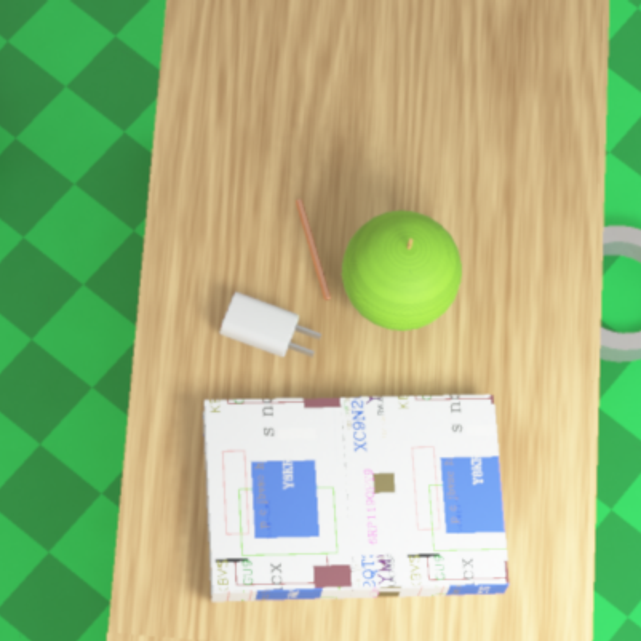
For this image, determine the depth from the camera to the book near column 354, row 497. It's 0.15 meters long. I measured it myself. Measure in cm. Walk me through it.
Actual span = 15.0 cm (from the question)
Edges: (209, 501), (501, 493)
Span in pixels = √((501 − 209)² + (501 − 493)²) = 292 px
Focal length ≈ 2630 px
Depth = focal length × actual span / span in pixels = 2630 × 15.0 / 292 = 135.1 cm
